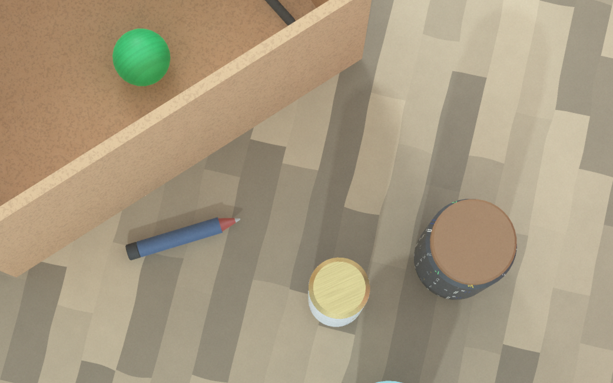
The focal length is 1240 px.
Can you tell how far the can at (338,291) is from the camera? Roughly 106 cm.
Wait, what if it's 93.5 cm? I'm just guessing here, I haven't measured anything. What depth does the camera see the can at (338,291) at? Roughly 106 cm.
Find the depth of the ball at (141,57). Roughly 117.3 cm.
